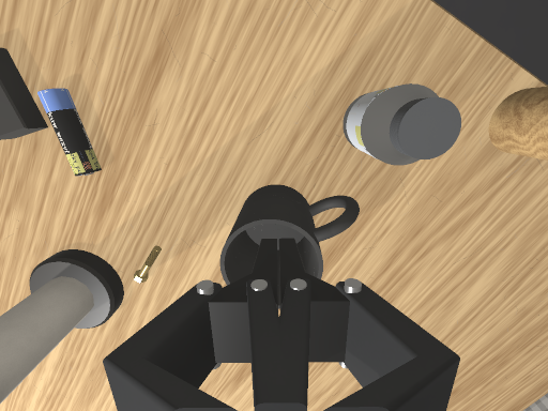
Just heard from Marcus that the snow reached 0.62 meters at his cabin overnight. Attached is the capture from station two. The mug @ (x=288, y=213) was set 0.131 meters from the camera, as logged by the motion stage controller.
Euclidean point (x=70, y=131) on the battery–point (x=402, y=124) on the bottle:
0.182 meters
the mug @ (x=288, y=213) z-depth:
0.131 meters
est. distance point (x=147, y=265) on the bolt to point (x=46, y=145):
0.105 meters
